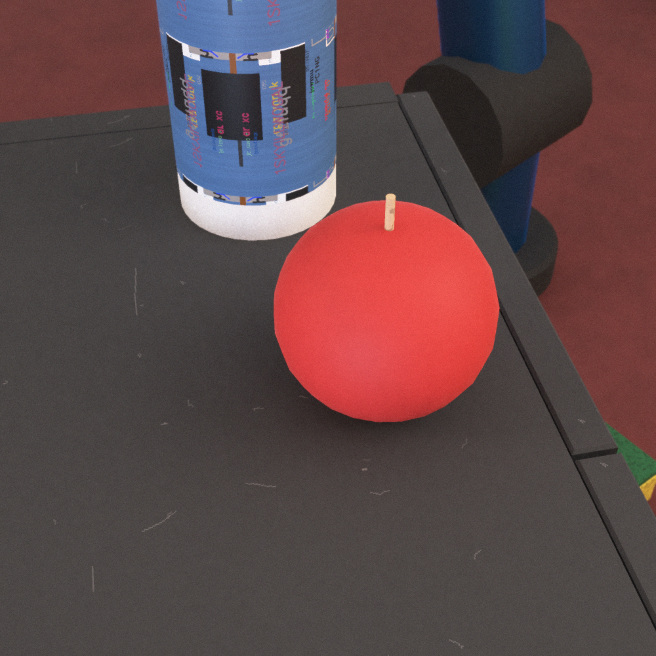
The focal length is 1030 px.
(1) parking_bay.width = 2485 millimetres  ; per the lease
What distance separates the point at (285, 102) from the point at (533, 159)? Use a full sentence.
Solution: Measured in 3D, the distance from the point at (285, 102) to the point at (533, 159) is 477 millimetres.
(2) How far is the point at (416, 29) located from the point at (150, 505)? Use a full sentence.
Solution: A string stretched from the point at (416, 29) to the point at (150, 505) would measure 999 millimetres.
